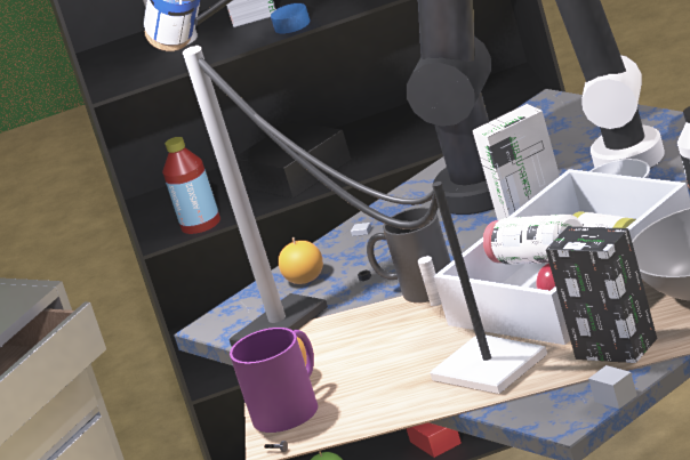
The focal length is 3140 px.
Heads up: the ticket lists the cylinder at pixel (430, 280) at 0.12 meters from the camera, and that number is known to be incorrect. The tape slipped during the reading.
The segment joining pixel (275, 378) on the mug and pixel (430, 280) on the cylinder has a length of 0.32 meters.
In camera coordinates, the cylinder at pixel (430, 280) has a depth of 4.21 meters.
